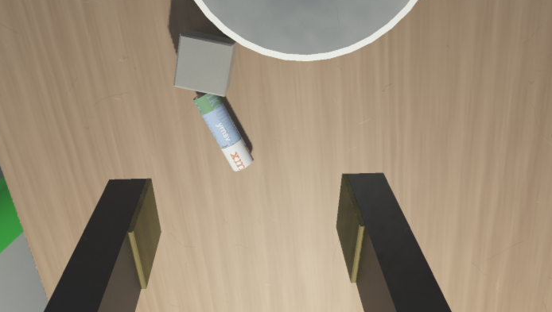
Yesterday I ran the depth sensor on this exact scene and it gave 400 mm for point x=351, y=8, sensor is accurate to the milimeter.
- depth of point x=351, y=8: 400 mm
